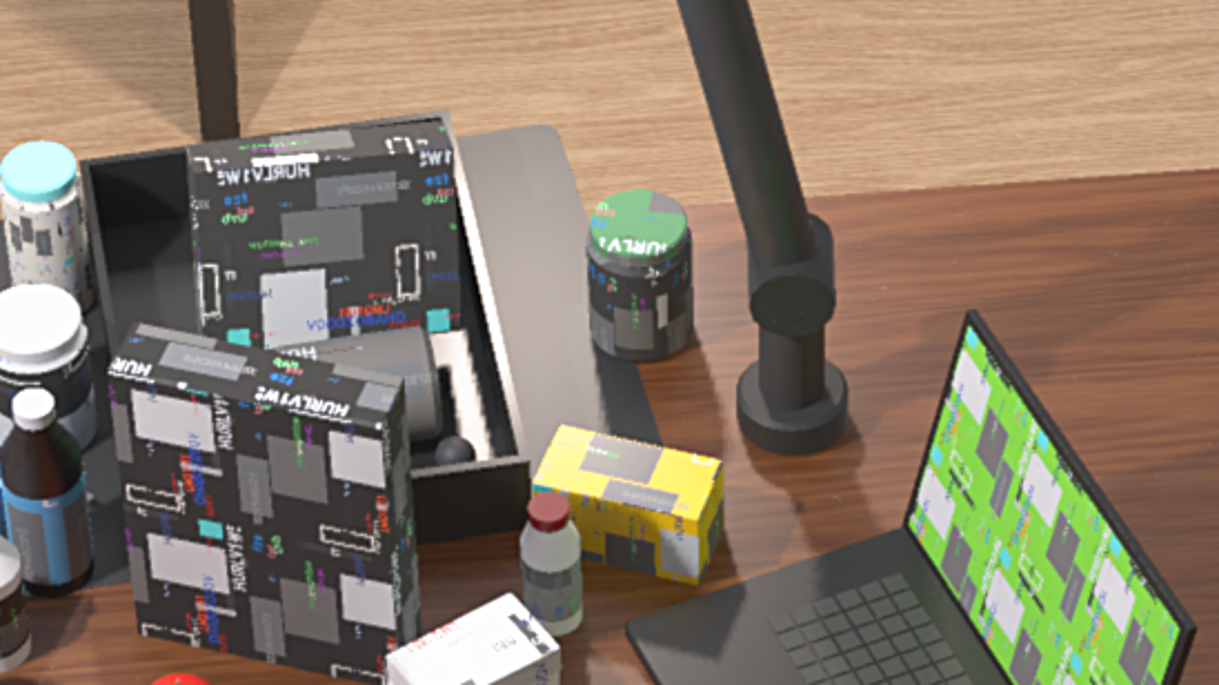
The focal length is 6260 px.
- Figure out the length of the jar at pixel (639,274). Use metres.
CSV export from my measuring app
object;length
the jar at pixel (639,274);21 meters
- It looks closer to 0.13 meters, so I'd double-check that 21 meters.
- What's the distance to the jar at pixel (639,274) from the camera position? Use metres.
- Roughly 4.85 meters from the viewpoint.
